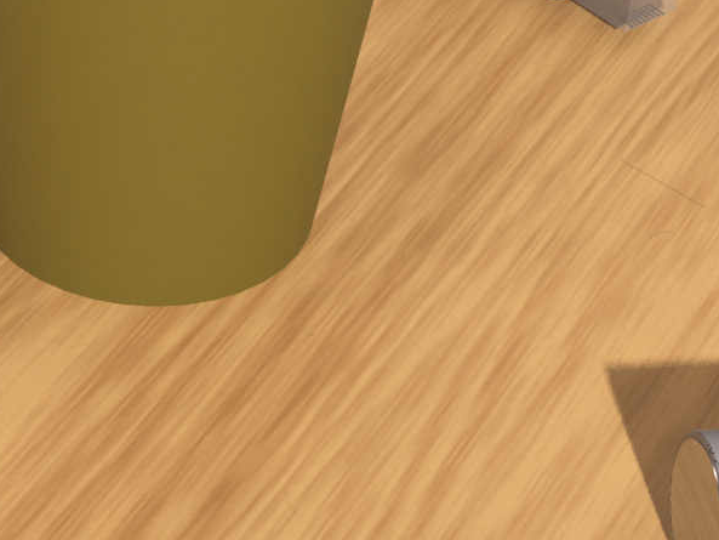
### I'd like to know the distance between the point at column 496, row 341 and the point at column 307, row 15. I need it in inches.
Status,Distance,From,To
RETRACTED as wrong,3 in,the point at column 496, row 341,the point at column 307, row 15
It comes to 2.3 in.

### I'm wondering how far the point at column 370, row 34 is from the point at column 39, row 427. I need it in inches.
Around 4.3 in.

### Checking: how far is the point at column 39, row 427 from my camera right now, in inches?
Its depth is about 13.9 in.

